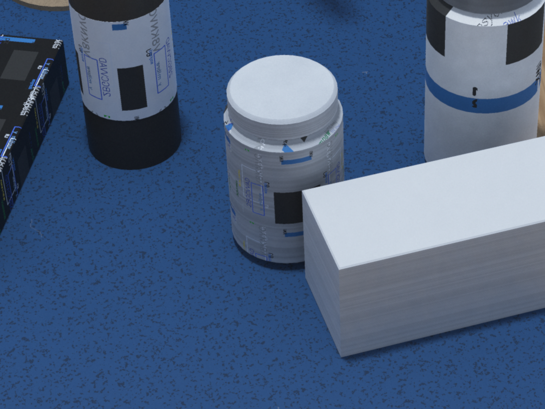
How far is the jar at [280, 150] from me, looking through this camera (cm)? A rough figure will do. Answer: 104 cm
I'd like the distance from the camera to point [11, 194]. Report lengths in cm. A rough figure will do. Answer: 115 cm
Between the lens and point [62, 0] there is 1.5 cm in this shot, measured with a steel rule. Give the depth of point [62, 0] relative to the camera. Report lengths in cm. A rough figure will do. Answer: That 1.5 cm doesn't fit this picture. I'd estimate 131 cm.
